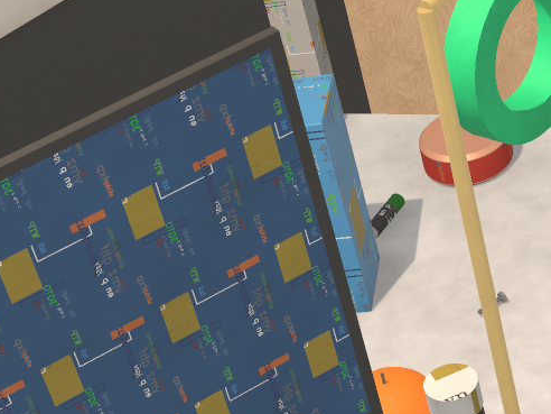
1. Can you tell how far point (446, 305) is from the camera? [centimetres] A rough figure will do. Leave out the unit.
146
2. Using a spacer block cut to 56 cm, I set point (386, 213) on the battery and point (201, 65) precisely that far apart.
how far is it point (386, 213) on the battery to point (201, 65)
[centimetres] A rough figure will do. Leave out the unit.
56
